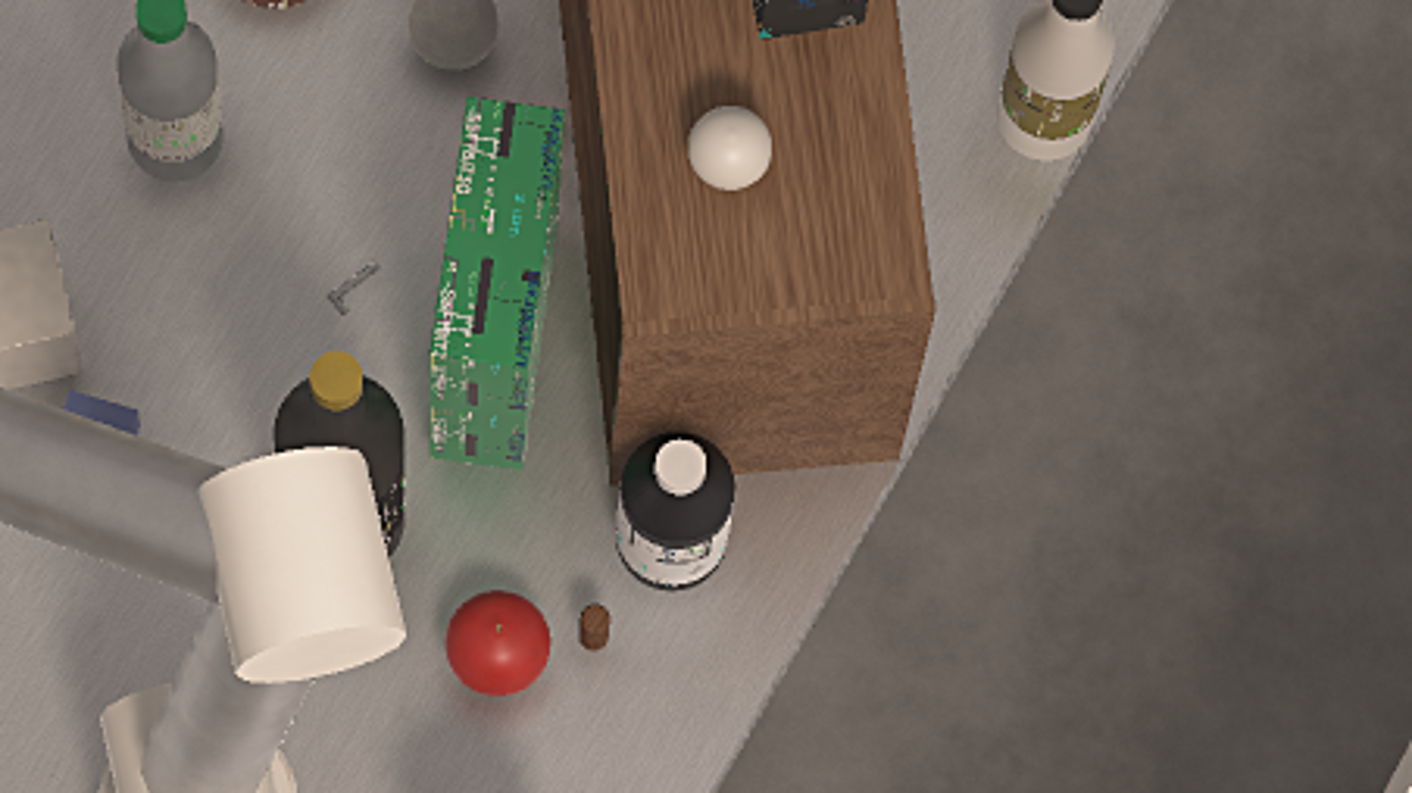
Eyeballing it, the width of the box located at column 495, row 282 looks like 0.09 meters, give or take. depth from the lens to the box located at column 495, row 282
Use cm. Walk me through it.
Real size ~ 6.2 cm
Edge pixels: (440, 275), (545, 290)
Apparent size = sqrt((545 - 440)**2 + (290 - 275)**2) = 106 px
Focal length ~ 6610 px
Distance from the camera = focal length * real size / apparent size = 6610 * 6.2 / 106 = 386.6 cm
